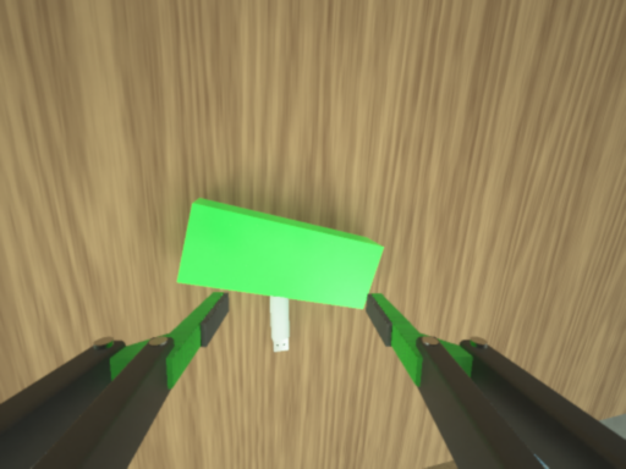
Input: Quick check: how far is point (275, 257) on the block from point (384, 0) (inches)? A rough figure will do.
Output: Approximately 7 in.
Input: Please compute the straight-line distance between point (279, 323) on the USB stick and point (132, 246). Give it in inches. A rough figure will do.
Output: Approximately 5 in.
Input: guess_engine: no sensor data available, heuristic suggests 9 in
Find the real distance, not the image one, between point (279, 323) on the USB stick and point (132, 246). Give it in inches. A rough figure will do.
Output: Approximately 5 in.
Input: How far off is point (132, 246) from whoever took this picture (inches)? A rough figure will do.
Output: Approximately 7 in.
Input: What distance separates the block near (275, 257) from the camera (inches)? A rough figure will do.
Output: Approximately 7 in.
